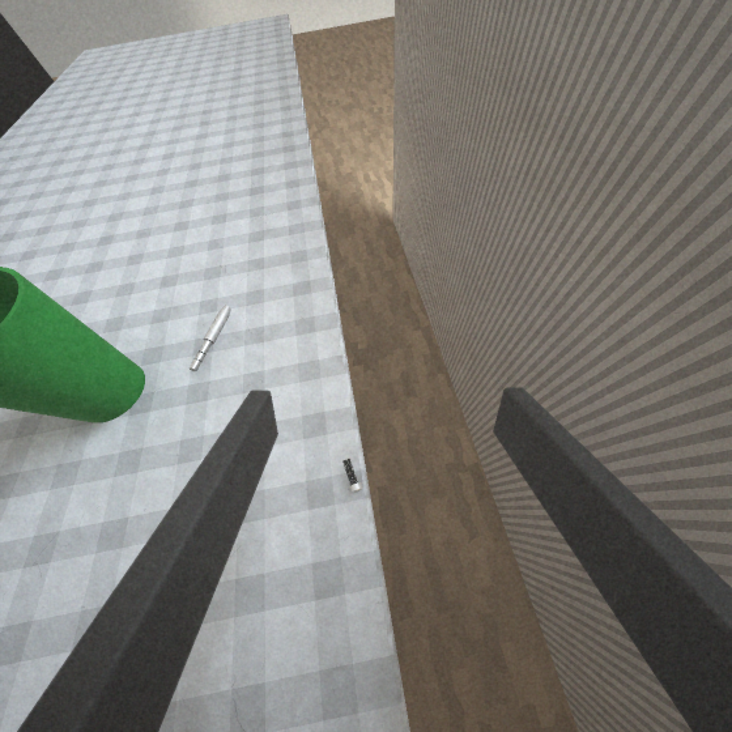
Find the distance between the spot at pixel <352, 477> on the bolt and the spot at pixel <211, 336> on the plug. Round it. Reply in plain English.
A straight line from the spot at pixel <352, 477> on the bolt to the spot at pixel <211, 336> on the plug would be 0.18 metres long.
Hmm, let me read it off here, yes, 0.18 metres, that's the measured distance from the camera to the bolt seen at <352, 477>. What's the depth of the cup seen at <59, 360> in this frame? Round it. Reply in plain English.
The camera sees the cup seen at <59, 360> at a depth of 0.17 metres.
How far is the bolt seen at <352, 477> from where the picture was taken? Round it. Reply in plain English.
The camera is separated from the bolt seen at <352, 477> by 0.18 metres.
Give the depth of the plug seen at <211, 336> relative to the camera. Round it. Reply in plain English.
Along the camera's viewing axis, the plug seen at <211, 336> is 0.24 metres out.
